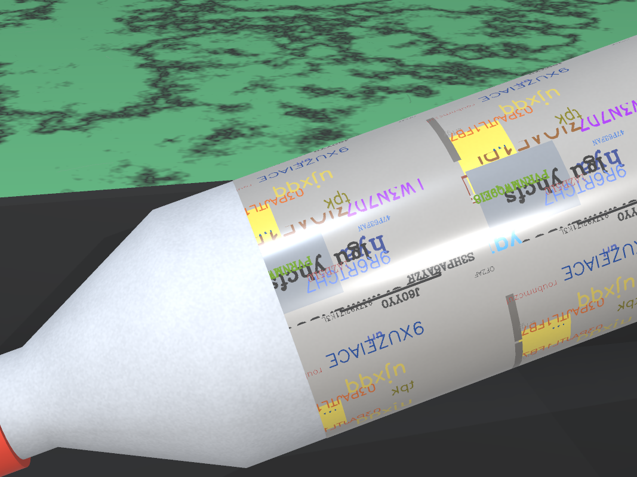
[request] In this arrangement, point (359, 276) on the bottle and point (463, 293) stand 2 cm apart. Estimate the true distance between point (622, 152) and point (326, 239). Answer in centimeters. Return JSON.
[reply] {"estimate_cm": 5.9}
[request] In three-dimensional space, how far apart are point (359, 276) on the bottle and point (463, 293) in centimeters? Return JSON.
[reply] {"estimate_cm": 2}
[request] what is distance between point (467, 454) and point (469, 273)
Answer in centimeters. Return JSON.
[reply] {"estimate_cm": 10.6}
